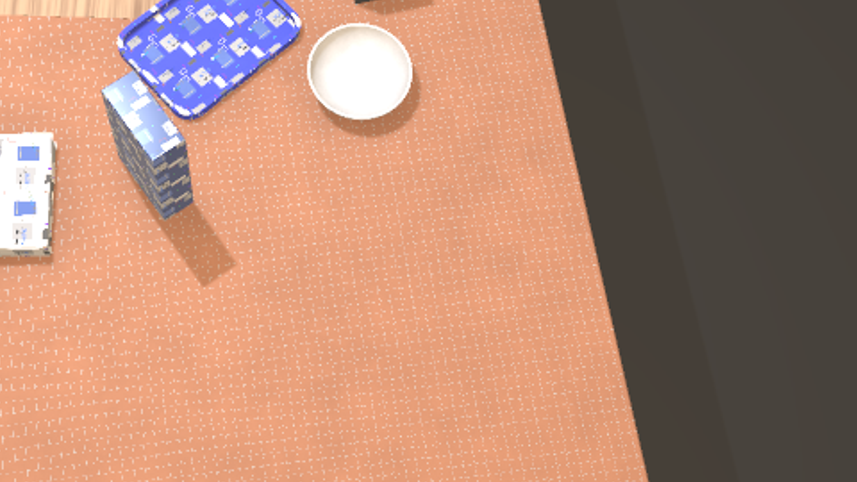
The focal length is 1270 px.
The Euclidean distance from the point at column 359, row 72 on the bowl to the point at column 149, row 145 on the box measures 31.7 cm.
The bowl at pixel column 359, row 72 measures 11.3 cm across.
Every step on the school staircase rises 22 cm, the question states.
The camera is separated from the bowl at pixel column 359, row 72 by 140.8 cm.
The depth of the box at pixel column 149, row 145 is 117.9 cm.
